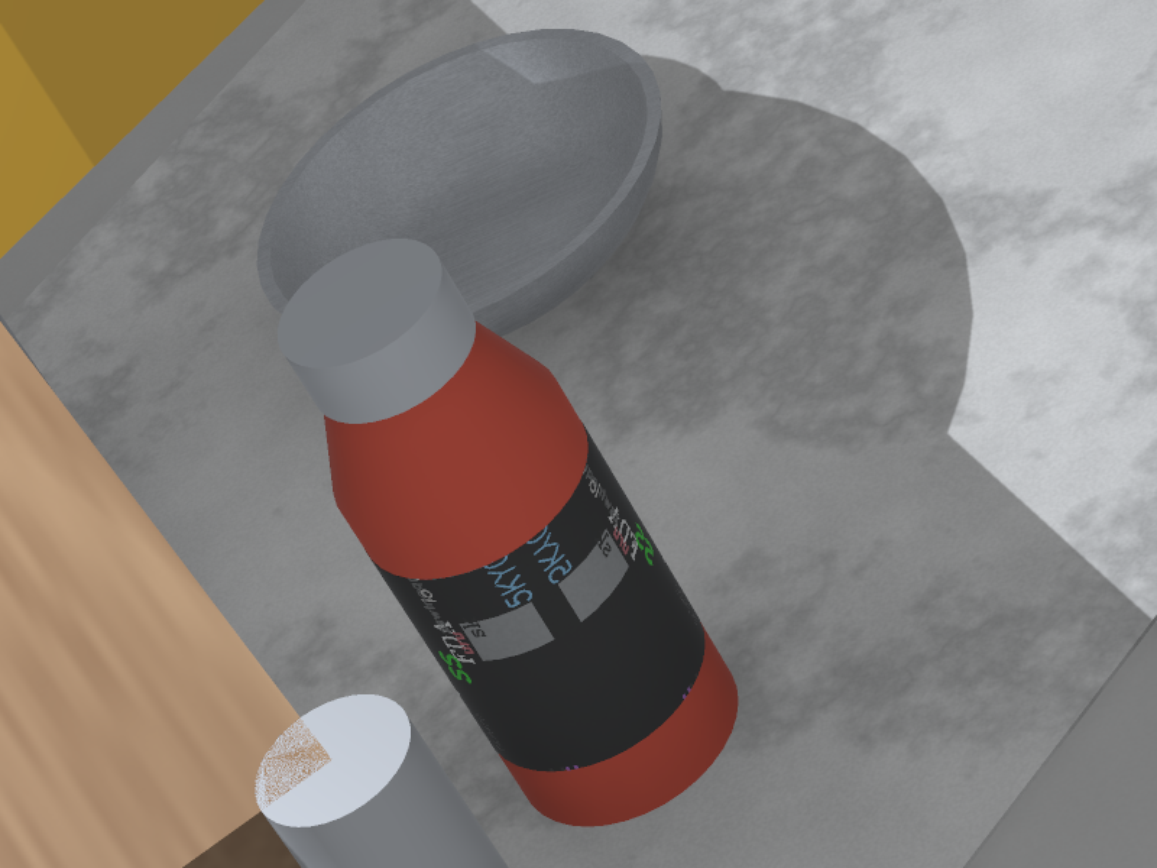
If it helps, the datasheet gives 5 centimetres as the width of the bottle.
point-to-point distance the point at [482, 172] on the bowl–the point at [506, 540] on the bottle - 25 centimetres
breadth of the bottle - 5 centimetres
